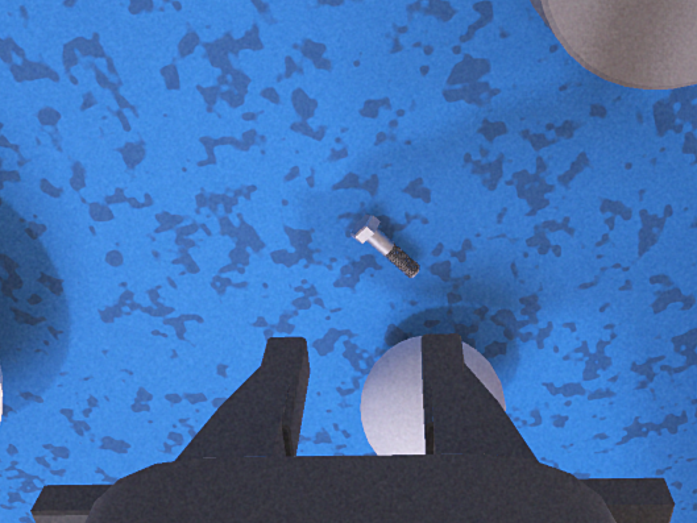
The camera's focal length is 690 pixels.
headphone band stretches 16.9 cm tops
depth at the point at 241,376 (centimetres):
23
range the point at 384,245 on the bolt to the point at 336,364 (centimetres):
5.1
